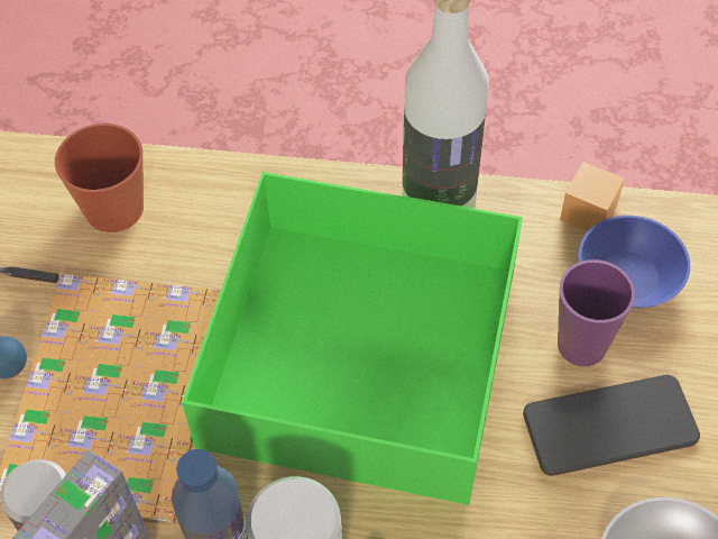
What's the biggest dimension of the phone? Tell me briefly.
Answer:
Roughly 14.9 centimeters.
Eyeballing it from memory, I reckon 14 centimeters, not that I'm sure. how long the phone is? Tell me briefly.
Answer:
It's 14.9 centimeters long.
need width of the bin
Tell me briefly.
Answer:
The bin: about 27 centimeters.
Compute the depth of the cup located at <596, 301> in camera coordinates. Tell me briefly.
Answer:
Close to 113 centimeters.
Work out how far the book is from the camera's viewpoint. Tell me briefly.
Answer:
Its depth is about 112.6 centimeters.
